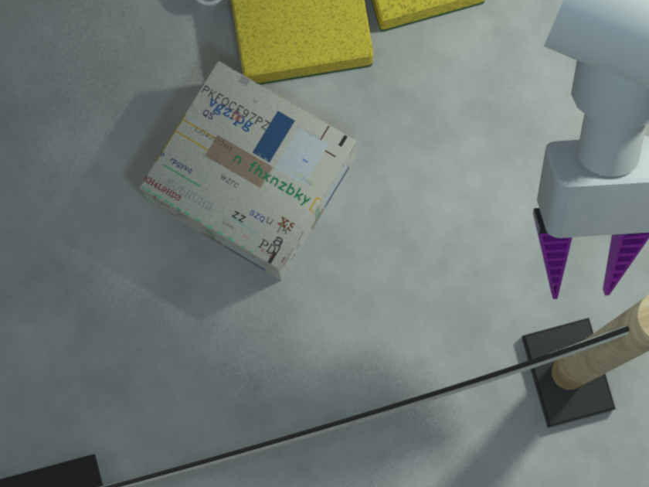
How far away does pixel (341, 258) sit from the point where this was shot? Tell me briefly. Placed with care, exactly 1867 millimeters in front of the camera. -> The stated value is 1867 millimeters.
